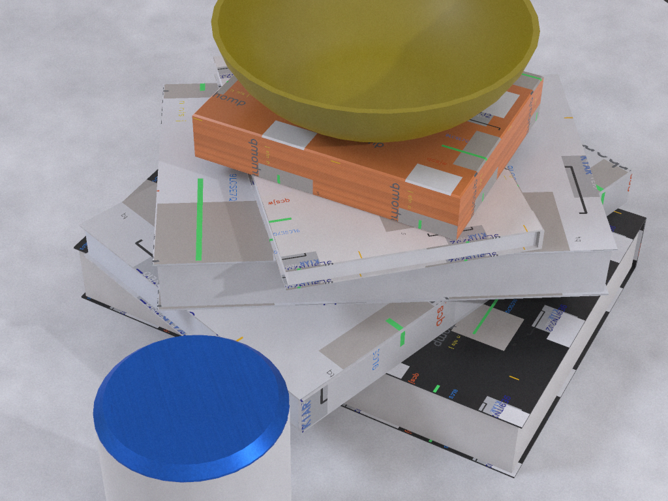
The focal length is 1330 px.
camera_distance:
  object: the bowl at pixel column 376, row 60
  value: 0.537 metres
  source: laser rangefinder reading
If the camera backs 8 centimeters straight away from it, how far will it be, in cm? 61.7 centimeters
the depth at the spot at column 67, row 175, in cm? 64.8 centimeters
